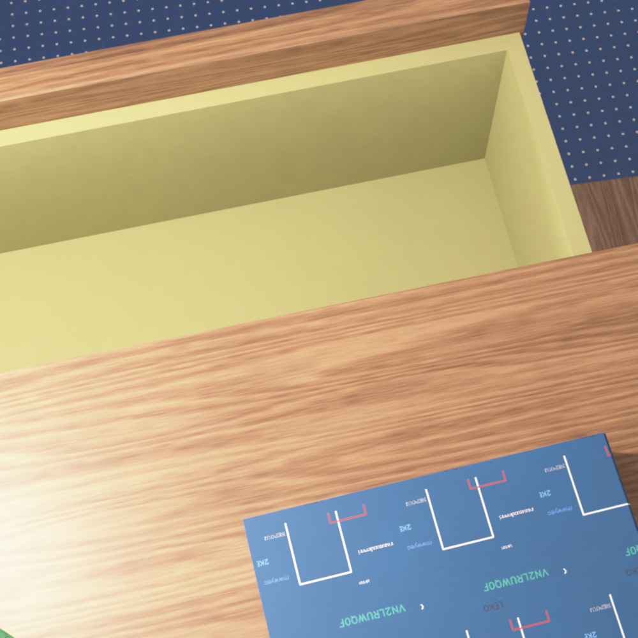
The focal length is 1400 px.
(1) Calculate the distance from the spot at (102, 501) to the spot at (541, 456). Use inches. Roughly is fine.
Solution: 6 in
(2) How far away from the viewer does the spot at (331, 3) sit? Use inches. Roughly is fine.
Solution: 92 in
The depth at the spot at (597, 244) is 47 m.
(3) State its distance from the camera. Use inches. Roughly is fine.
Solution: Roughly 47 in. The 47 m figure must have the wrong number or unit.
